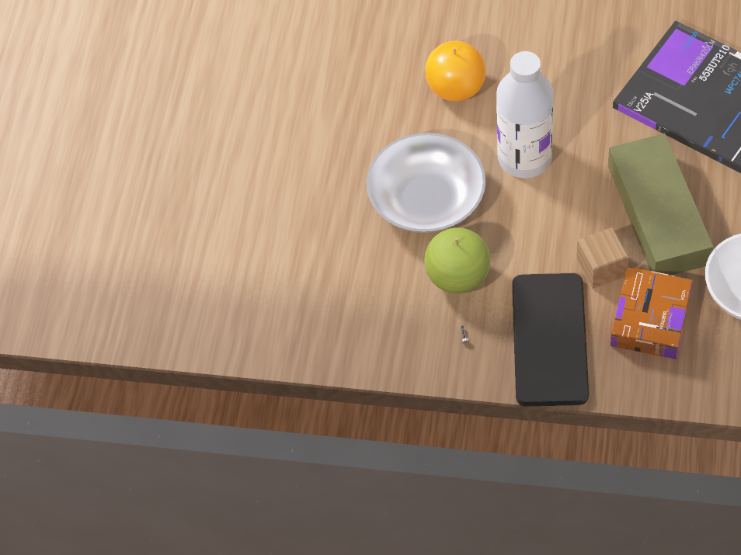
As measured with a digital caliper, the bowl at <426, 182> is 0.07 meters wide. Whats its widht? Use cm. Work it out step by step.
Actual span = 7.0 cm (given)
There's nothing to calculate: the width is 7.0 cm.
